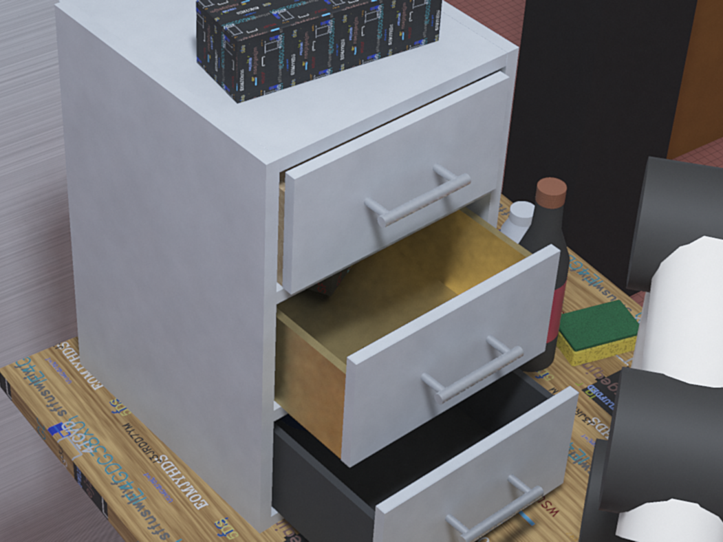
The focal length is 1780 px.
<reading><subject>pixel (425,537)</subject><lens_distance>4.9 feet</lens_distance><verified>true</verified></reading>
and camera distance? The depth is 4.9 feet.
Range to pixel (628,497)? That's 3.8 feet.
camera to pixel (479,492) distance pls That's 5 feet.
